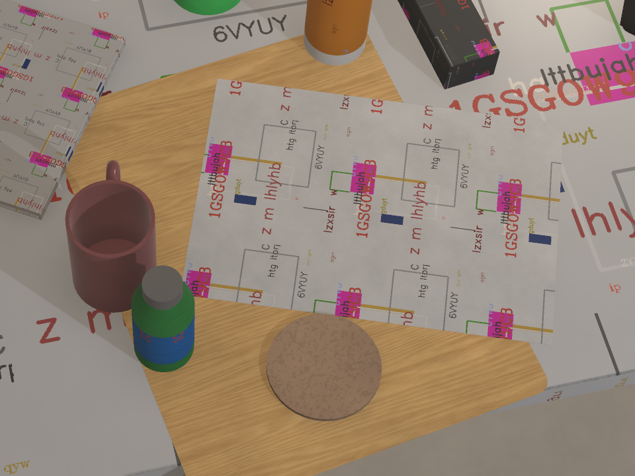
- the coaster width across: 0.09 m
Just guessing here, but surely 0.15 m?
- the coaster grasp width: 0.09 m
